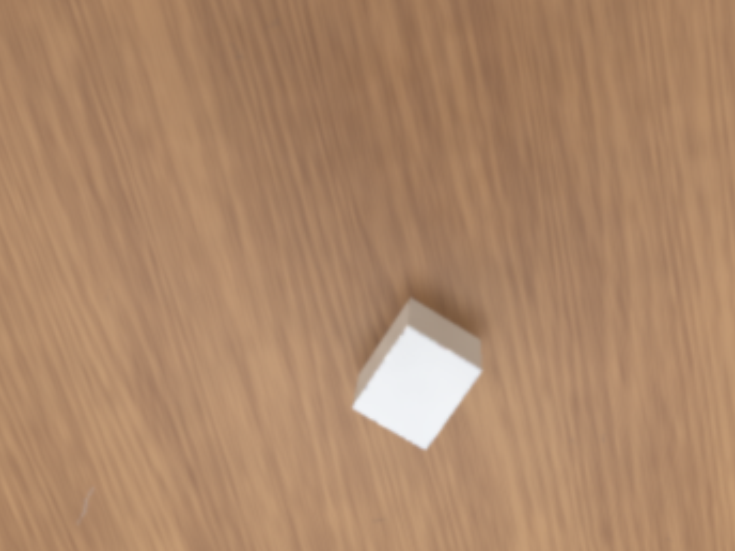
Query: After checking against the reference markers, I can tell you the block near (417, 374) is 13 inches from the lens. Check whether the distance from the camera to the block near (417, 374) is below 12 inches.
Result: Nope.
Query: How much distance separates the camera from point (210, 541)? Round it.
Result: 15 inches.
